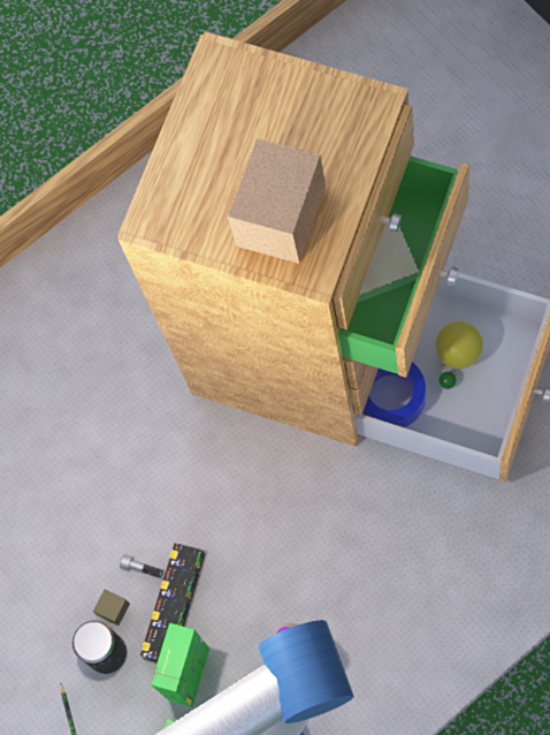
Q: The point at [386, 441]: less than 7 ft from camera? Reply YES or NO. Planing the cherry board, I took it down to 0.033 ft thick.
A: NO.
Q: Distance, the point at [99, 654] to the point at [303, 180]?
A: 3 ft.
